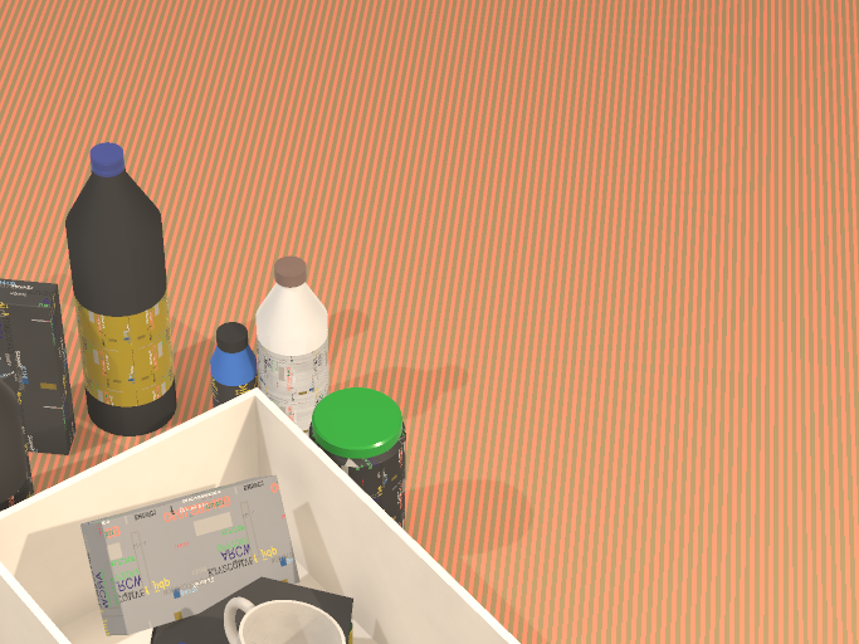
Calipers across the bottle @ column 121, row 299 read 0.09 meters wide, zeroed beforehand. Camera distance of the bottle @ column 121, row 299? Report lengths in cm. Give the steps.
Physical size ~ 9.0 cm (your figure)
Endpoints: (73, 293), (166, 285)
Size in pixels = sqrt((166 - 73)**2 + (293 - 285)**2) = 93 px
Focal length ~ 2350 px
Distance = focal length * physical size / size in pixels = 2350 * 9.0 / 93 = 227.4 cm
